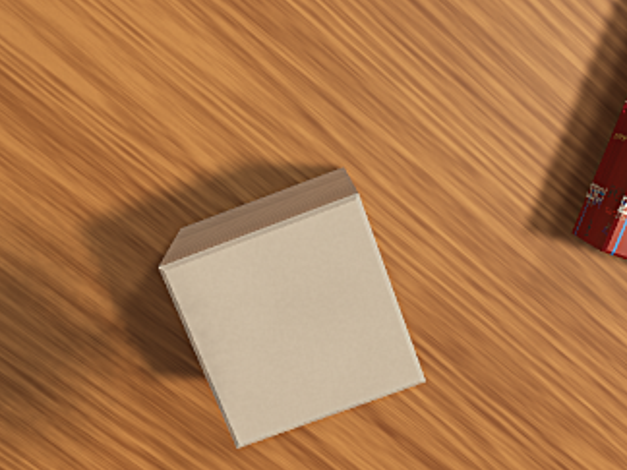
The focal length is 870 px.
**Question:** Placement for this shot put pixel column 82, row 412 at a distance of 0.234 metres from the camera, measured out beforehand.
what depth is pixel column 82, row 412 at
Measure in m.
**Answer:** Based on your figure, 0.234 metres.

